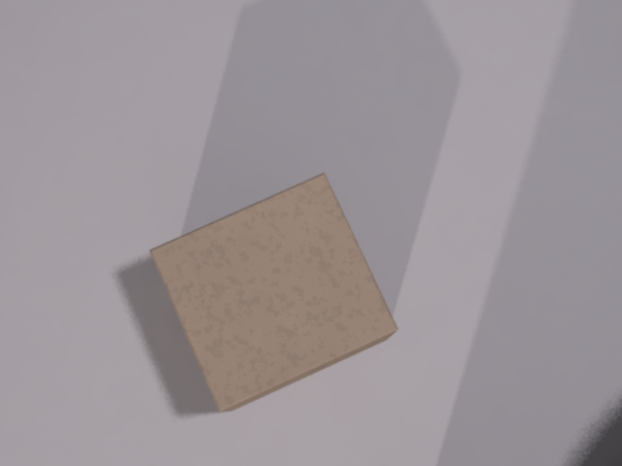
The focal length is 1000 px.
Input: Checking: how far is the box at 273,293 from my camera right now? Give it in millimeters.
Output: About 349 mm from the camera.
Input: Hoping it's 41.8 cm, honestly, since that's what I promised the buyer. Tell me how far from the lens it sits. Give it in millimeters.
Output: It's roughly 349 mm from the lens.
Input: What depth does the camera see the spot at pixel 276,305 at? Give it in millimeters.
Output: About 348 mm from the camera.
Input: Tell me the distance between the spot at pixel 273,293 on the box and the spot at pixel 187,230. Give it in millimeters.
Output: Estimated: 77 mm.
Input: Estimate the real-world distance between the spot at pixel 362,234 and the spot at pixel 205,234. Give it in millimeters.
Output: About 83 mm, straight-line.
